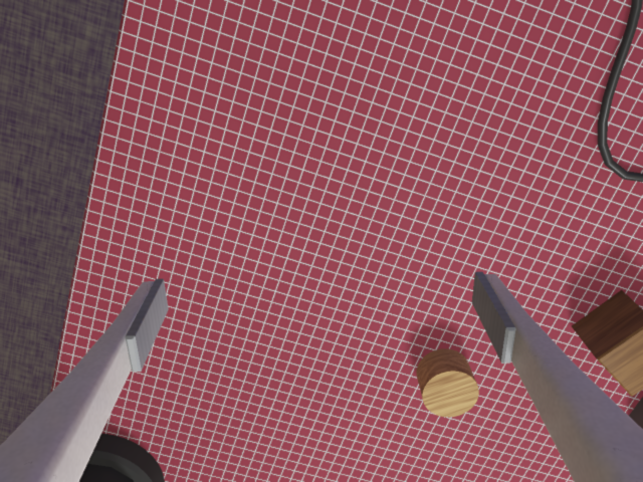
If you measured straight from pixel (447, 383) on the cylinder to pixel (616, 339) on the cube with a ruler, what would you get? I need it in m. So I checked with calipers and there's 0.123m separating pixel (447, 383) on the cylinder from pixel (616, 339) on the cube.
0.123m
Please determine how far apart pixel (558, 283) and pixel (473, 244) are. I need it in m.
0.075m
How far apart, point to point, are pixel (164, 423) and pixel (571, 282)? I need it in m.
0.351m
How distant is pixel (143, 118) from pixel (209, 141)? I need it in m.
0.046m
